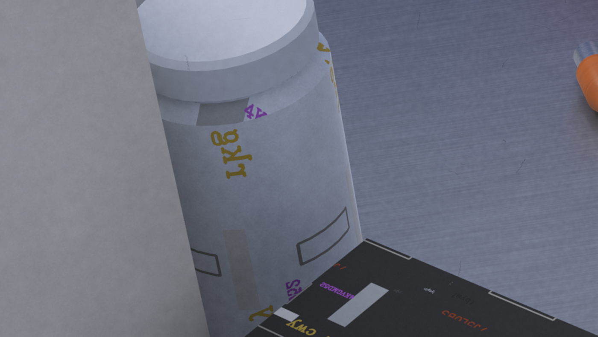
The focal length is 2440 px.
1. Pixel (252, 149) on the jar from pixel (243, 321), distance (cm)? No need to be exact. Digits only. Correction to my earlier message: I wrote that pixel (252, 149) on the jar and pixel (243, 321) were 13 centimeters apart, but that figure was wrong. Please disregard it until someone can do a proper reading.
7
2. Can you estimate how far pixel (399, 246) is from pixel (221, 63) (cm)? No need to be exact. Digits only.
14
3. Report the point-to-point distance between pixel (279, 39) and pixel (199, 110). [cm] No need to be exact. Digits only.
3
